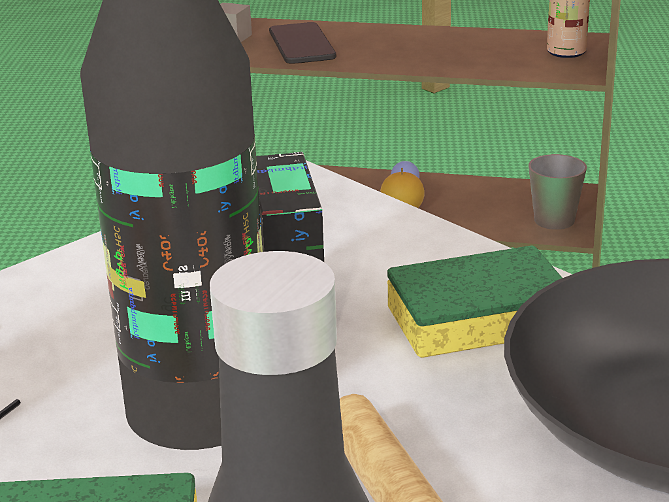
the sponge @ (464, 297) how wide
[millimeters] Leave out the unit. 82
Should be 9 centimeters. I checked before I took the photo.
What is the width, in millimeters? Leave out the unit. 90
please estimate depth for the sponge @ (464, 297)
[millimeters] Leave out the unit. 758
